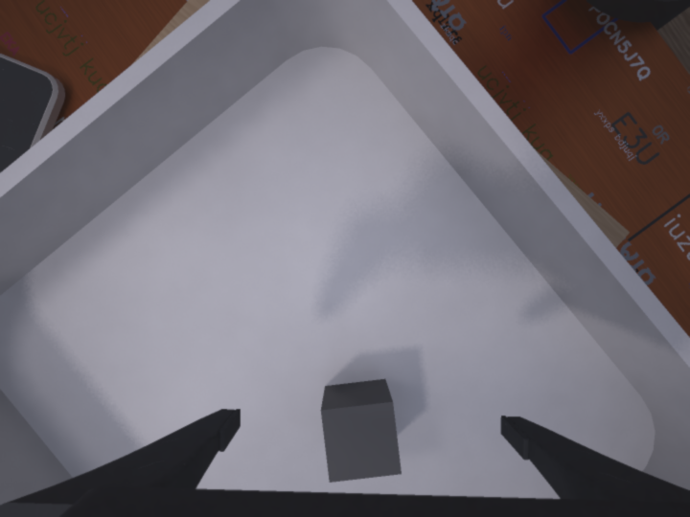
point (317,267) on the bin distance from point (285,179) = 5.2 cm
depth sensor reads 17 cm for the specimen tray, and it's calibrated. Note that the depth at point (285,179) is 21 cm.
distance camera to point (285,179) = 21 cm
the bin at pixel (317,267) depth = 21 cm
